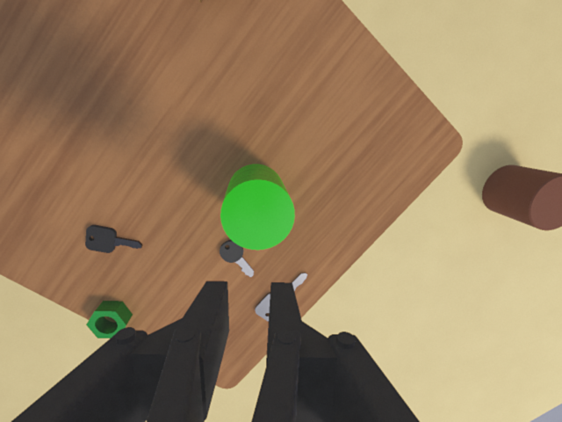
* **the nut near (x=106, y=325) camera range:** 23 cm.
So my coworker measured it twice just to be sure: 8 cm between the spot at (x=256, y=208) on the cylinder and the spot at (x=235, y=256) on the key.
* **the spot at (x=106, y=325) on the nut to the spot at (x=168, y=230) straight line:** 10 cm.
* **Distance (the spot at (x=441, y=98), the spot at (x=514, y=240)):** 15 cm.
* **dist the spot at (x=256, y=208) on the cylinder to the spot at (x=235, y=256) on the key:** 8 cm.
